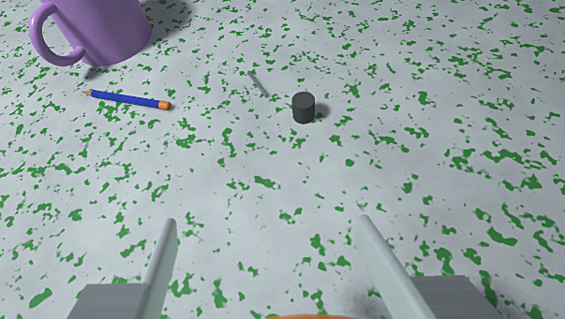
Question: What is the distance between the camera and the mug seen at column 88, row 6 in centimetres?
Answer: 27.7

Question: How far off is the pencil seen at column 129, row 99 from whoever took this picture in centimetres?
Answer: 29.1

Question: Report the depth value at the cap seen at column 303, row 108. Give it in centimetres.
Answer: 25.7

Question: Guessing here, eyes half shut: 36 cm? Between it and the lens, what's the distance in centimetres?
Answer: 25.7

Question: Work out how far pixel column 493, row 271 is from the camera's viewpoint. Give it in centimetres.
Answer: 20.8

